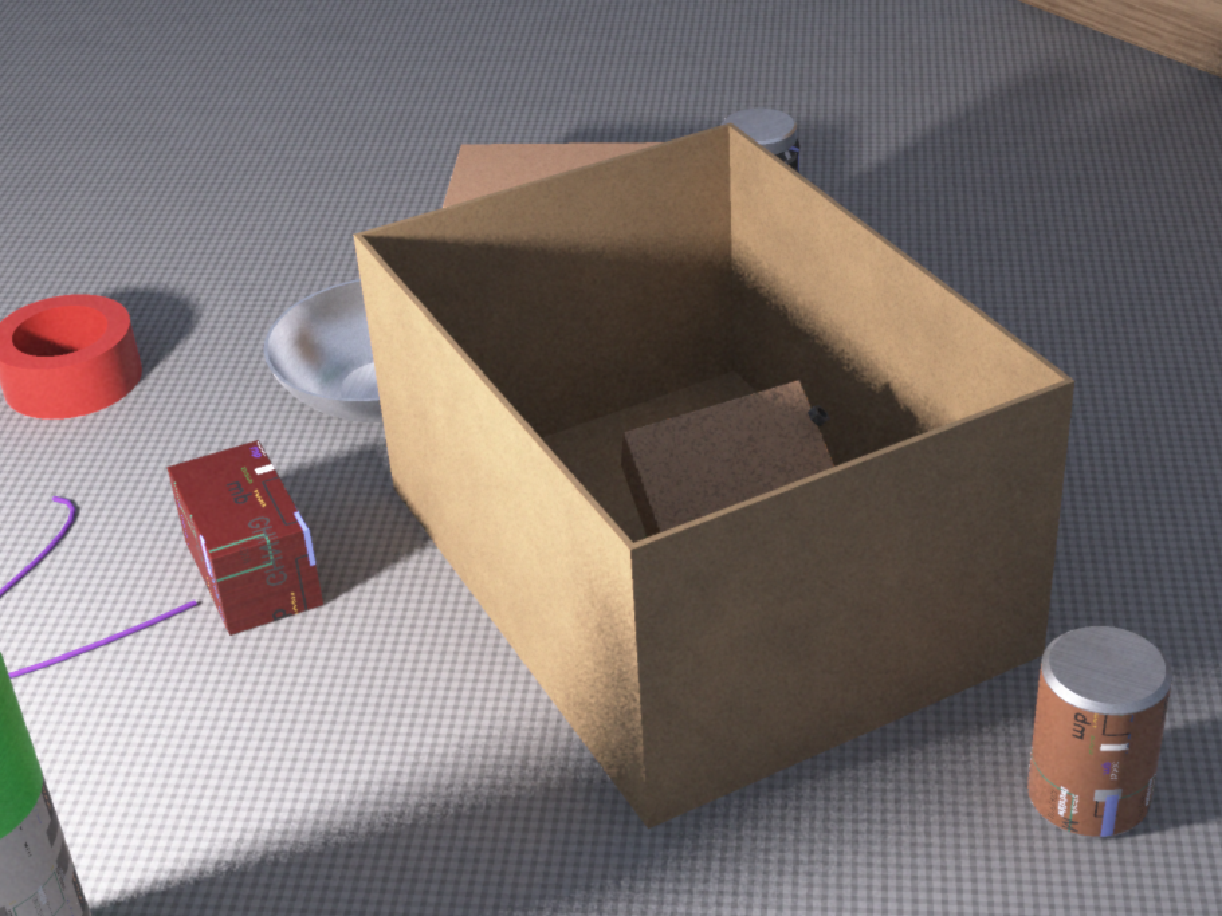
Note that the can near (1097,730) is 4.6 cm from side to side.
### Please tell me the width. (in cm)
The answer is 4.6cm.

